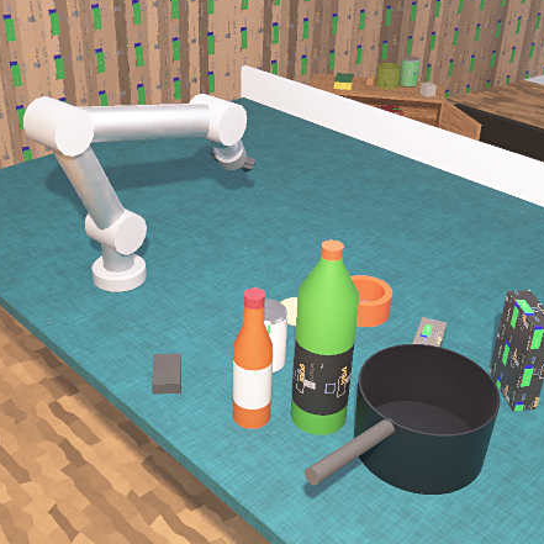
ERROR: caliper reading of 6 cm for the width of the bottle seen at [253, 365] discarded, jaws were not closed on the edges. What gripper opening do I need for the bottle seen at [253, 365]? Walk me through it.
Distance from the camera ≈ 111.1 cm
Edges: (233, 358), (271, 358)
Span in pixels = 271 - 233 = 38 px
Focal length ≈ 750 px
Actual span = distance from the camera · span in pixels / focal length = 111.1 · 38 / 750 = 5.6 cm
